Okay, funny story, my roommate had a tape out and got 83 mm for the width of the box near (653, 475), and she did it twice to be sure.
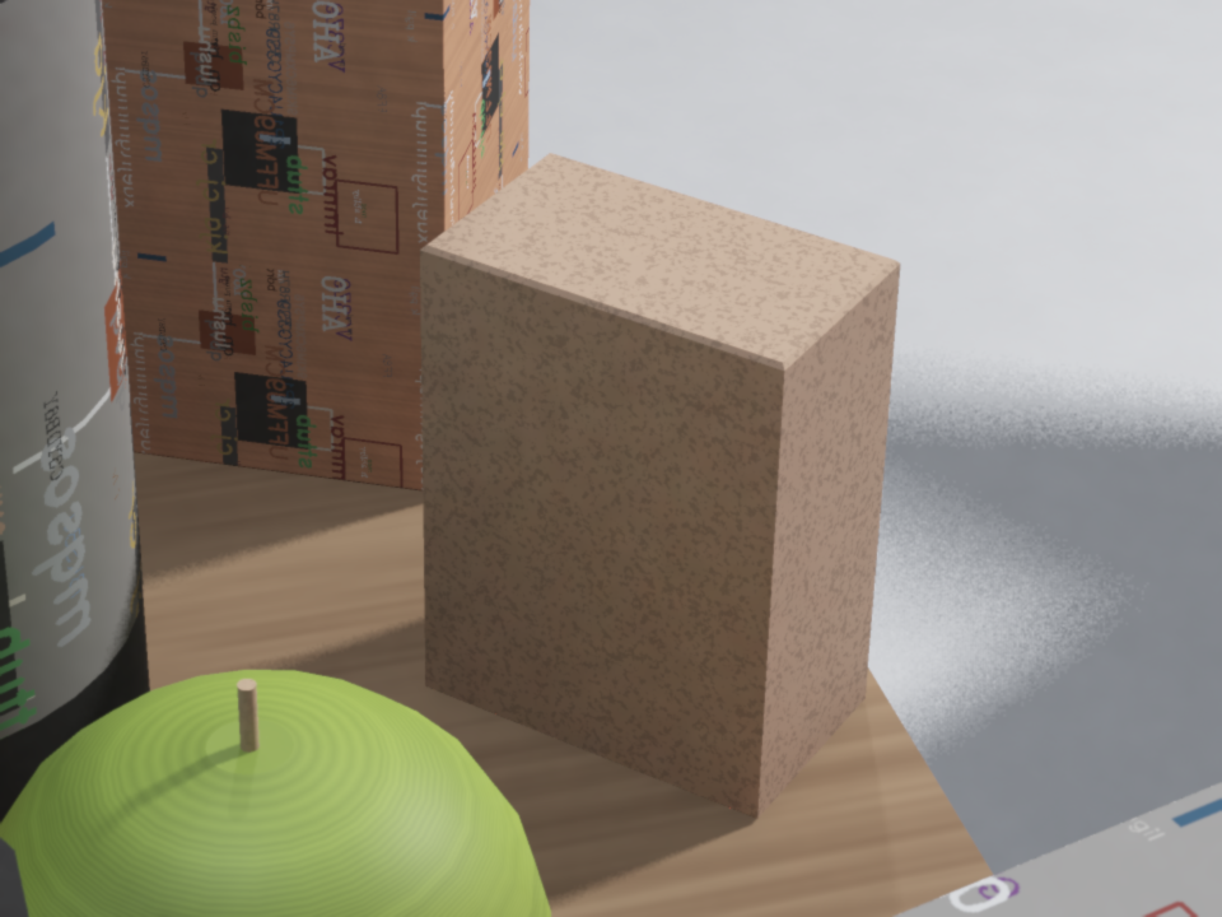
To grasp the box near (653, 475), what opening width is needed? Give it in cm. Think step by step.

Real span ≈ 8.3 cm (your figure)
So the width is 8.3 cm.
